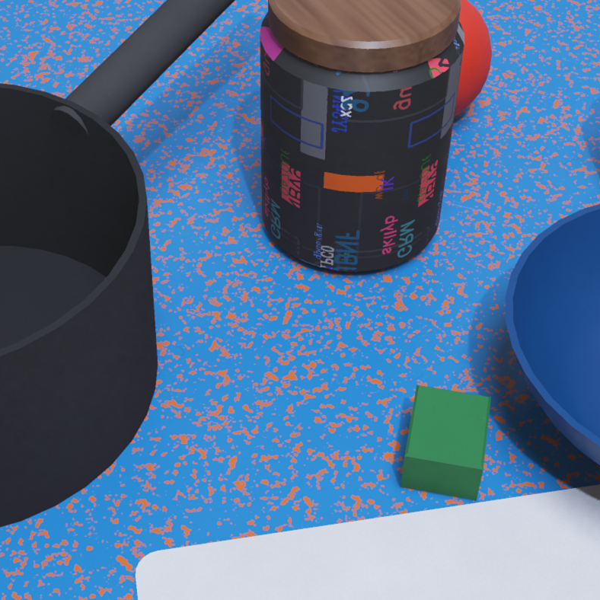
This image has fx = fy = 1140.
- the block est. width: 3 centimeters
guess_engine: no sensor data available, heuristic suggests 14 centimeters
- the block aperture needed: 3 centimeters
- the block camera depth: 44.2 centimeters
